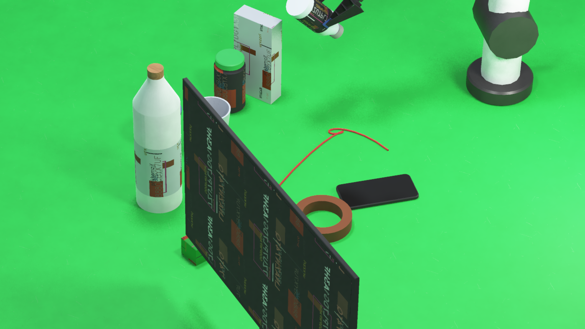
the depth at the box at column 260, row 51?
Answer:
4.26 m
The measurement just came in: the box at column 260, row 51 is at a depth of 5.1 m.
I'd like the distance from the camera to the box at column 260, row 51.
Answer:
5.1 m
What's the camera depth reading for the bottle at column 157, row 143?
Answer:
4.73 m
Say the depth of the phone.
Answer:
4.92 m
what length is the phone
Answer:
0.18 m
